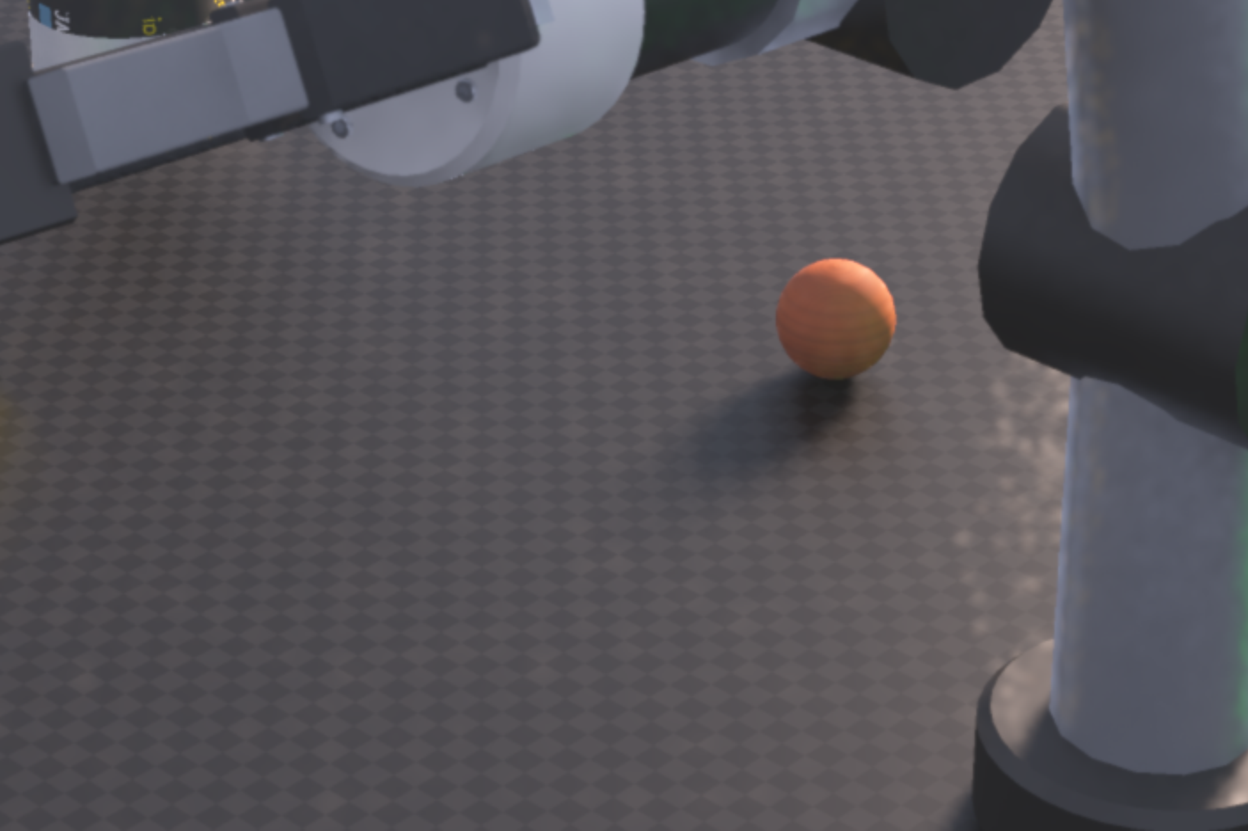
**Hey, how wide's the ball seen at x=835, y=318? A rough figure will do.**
0.04 meters.

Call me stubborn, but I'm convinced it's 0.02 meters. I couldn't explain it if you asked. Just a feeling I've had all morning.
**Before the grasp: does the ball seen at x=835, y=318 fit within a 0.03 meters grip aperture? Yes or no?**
No.

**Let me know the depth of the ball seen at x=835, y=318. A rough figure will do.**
1.17 meters.

